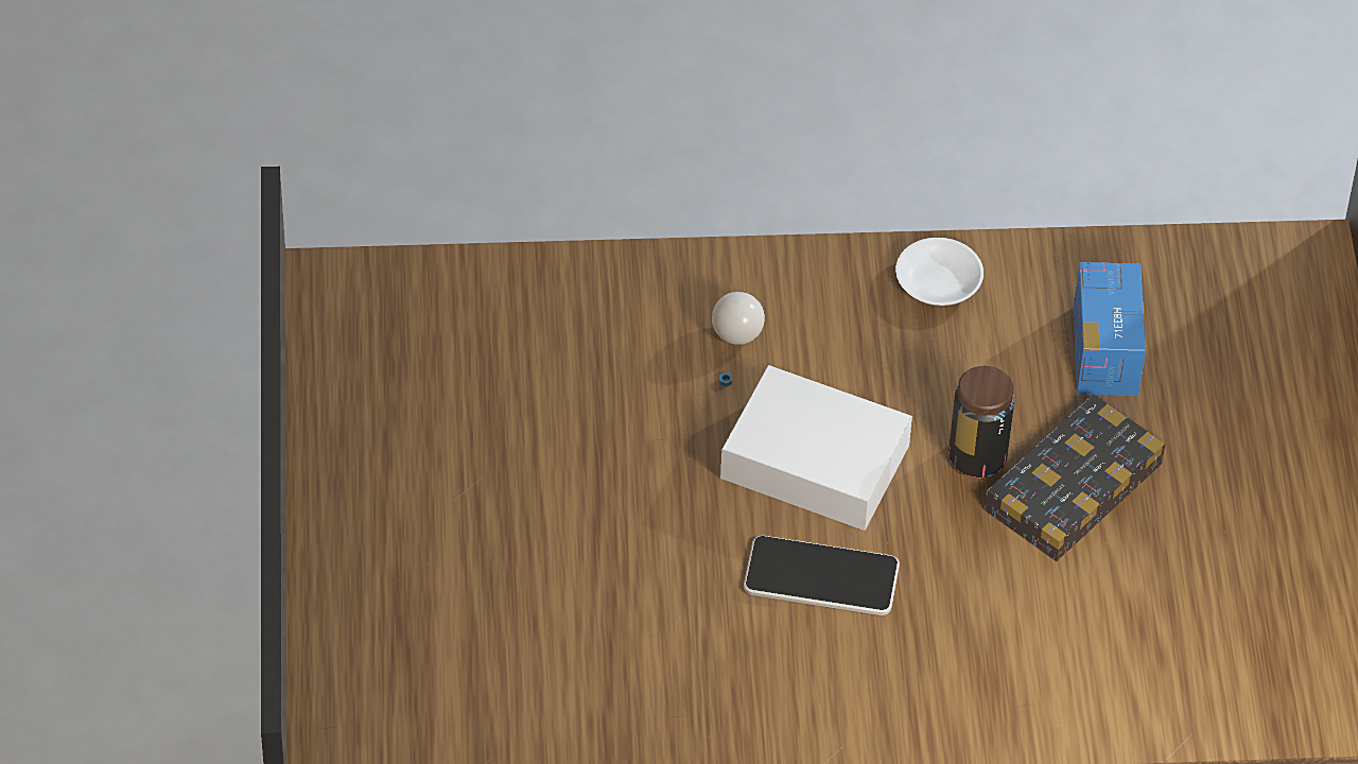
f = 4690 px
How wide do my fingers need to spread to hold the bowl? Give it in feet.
0.3 ft
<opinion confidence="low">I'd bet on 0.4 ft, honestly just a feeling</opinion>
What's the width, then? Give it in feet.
0.3 ft
